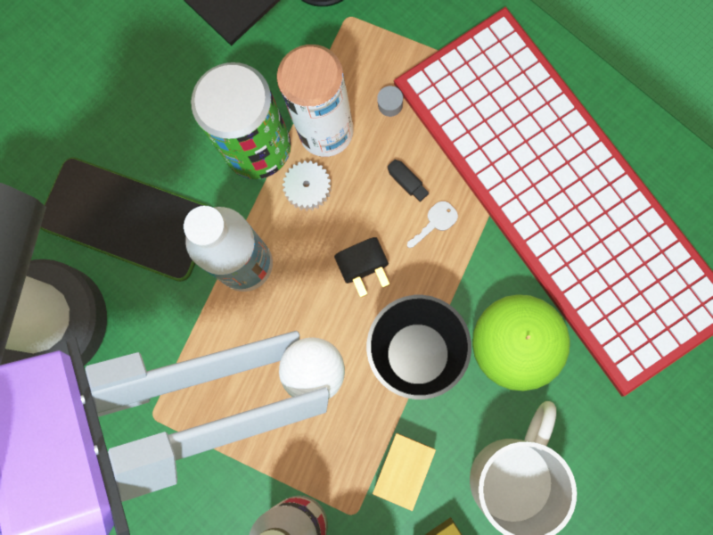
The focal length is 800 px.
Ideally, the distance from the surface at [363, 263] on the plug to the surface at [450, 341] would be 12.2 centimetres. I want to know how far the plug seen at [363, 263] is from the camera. 71.7 centimetres
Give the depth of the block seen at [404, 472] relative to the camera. 67.4 centimetres
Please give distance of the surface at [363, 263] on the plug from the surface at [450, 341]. 10.4 centimetres
